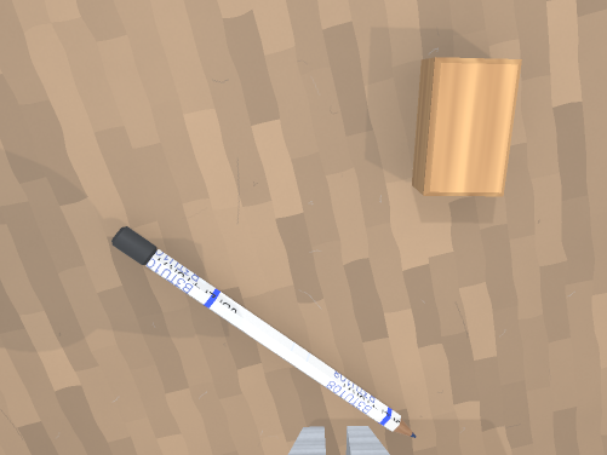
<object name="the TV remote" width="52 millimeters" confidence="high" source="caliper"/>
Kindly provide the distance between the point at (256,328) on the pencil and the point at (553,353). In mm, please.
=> 108 millimeters
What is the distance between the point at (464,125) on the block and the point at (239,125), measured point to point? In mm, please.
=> 66 millimeters
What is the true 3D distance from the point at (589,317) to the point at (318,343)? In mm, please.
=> 98 millimeters
